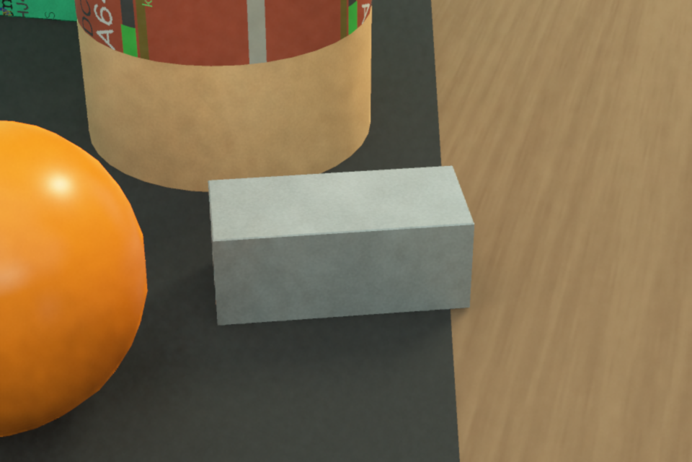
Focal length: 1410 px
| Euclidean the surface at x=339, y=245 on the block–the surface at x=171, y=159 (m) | 0.08 |
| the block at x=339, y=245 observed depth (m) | 0.34 |
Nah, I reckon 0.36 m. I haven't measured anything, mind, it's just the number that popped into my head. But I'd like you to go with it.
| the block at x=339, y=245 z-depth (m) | 0.34 |
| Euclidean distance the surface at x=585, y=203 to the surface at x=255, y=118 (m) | 0.1 |
